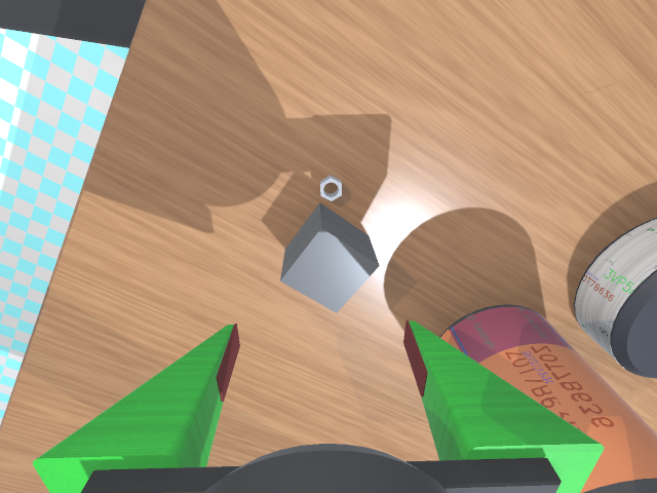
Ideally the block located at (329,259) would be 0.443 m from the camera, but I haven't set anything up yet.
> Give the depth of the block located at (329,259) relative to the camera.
Roughly 0.141 m.
